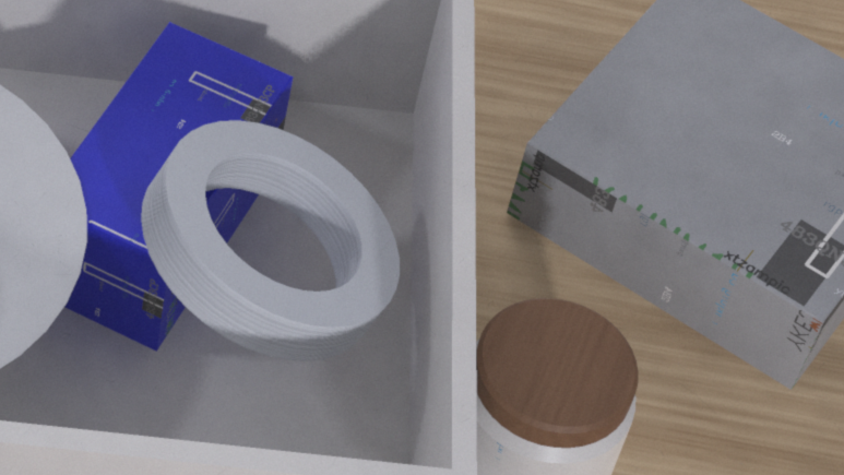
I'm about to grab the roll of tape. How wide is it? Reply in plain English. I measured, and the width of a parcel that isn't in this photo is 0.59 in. 4.4 in wide.
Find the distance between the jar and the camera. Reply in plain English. I'd say 41.6 in.
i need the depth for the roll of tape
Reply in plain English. Looks like 41.7 in.
